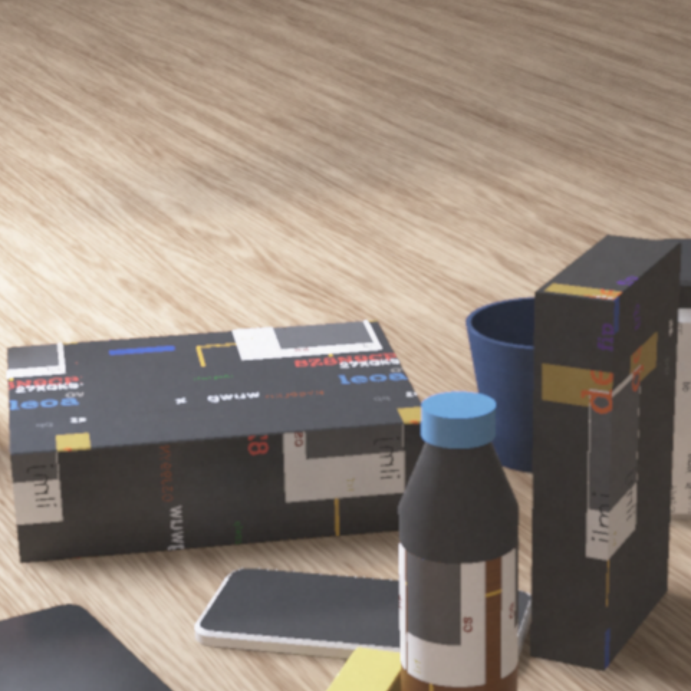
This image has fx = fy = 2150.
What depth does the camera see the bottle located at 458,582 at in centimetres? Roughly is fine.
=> 87 cm.
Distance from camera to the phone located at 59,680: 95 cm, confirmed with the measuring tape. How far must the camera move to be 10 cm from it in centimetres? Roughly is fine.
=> 85 cm.
